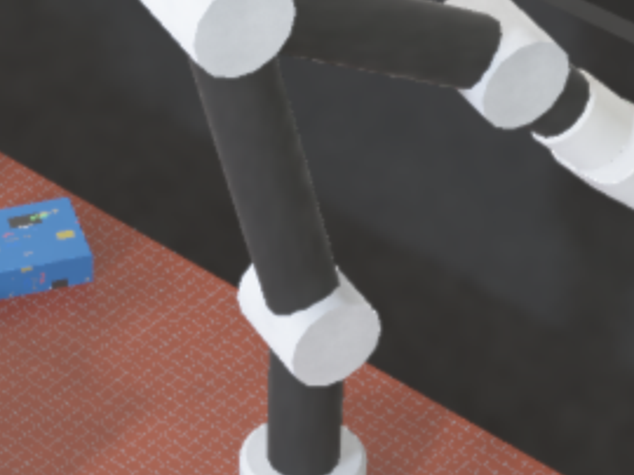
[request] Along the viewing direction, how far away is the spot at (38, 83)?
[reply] 2.54 metres
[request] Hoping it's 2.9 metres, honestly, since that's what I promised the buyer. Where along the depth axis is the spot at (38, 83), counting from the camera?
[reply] 2.54 metres
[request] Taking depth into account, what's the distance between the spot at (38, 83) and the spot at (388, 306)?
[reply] 0.41 metres
